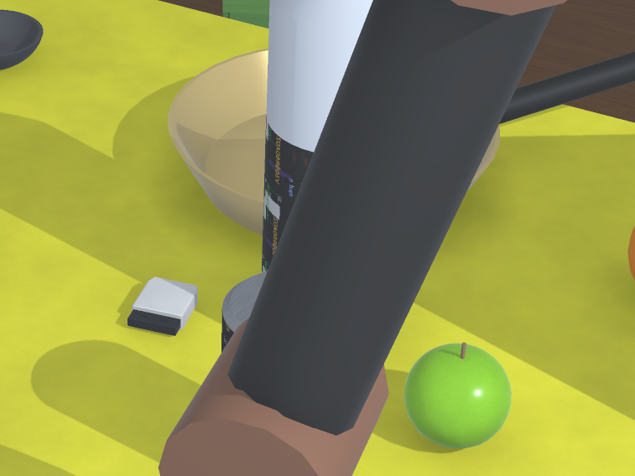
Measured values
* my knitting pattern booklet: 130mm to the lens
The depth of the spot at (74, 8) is 1348mm.
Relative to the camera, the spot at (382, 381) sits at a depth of 696mm.
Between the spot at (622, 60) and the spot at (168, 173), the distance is 353mm.
